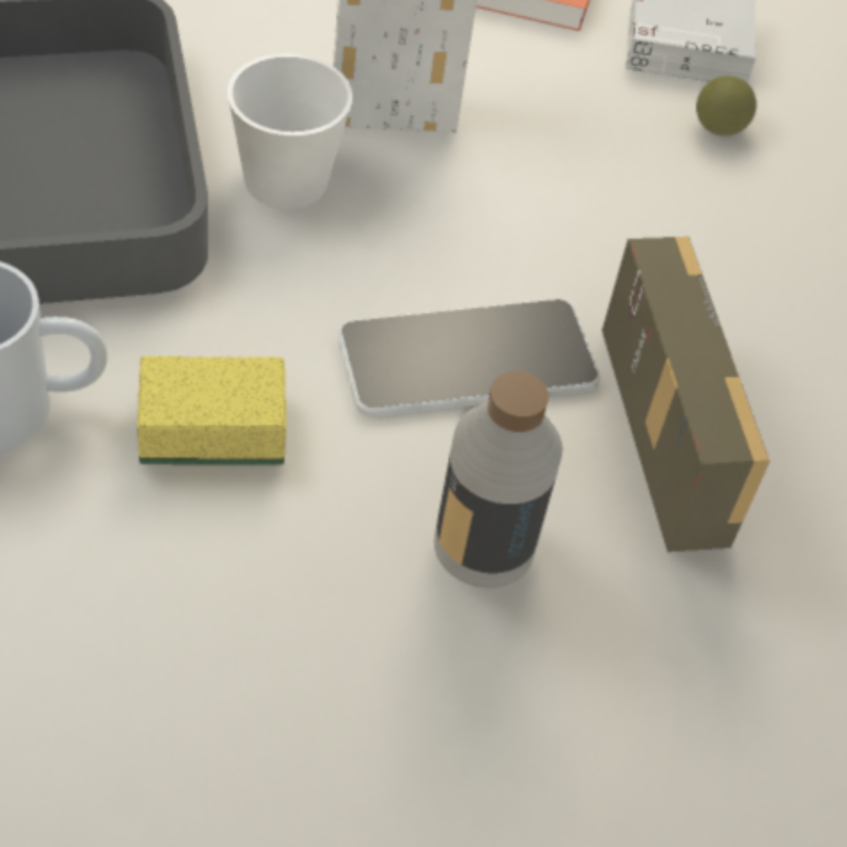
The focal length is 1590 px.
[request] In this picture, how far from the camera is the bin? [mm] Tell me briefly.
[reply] Looks like 1099 mm.
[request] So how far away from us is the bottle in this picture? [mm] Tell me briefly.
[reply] Roughly 821 mm.
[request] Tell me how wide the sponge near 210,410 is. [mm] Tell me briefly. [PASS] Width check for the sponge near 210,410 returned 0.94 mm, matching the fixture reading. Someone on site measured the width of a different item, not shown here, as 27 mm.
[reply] Roughly 85 mm. The 0.94 mm figure must have the wrong number or unit.
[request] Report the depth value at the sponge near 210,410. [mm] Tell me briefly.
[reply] Somewhere near 917 mm.
